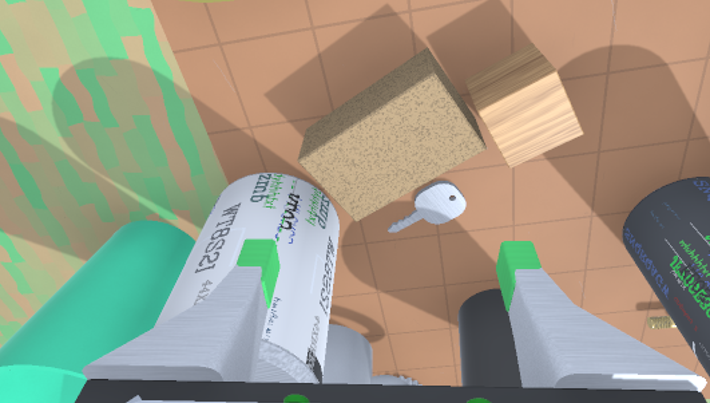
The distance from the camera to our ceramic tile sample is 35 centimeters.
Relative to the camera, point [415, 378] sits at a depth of 37 centimeters.
